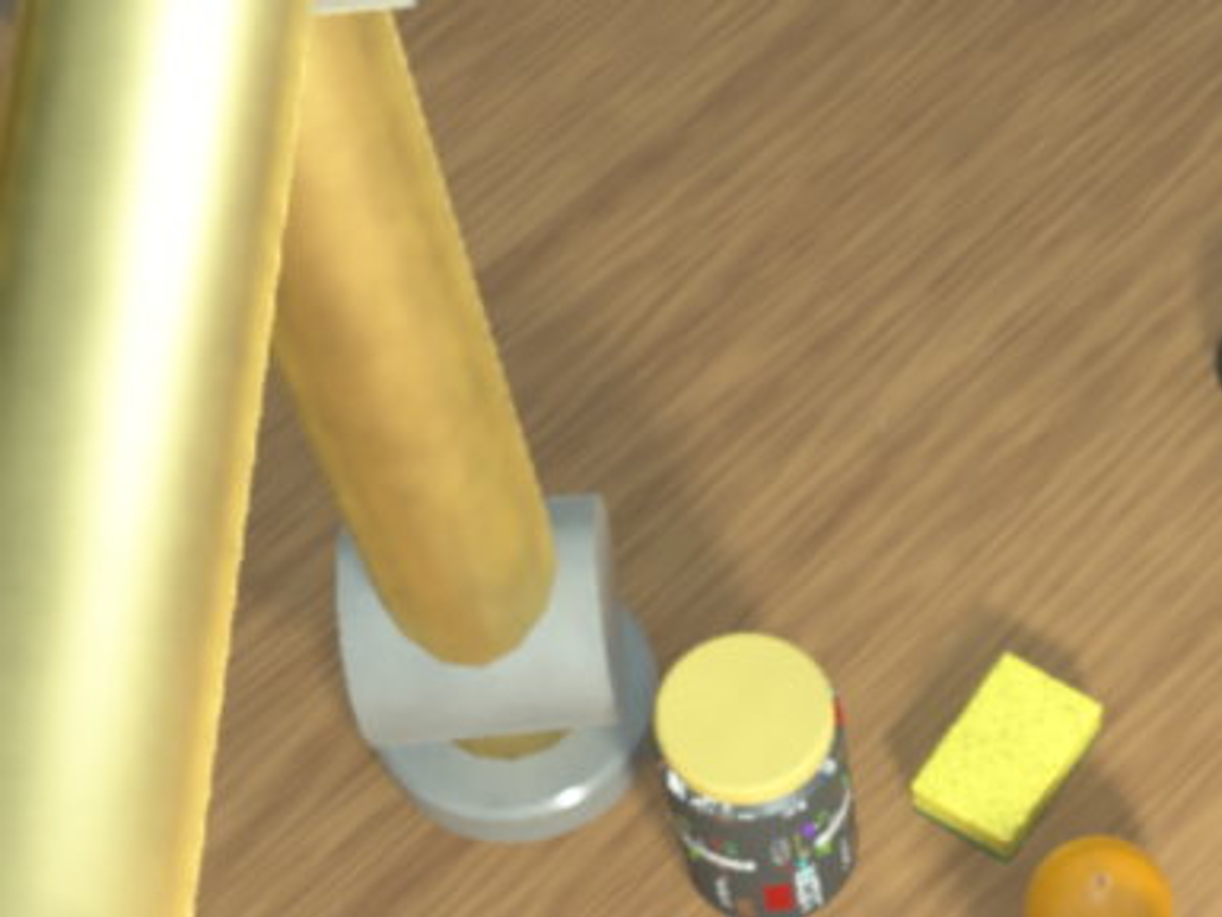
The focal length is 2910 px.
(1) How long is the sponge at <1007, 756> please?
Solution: 9 cm
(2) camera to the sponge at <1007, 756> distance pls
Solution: 139 cm
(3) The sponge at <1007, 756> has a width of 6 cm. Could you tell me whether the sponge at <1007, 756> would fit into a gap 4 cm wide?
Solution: No
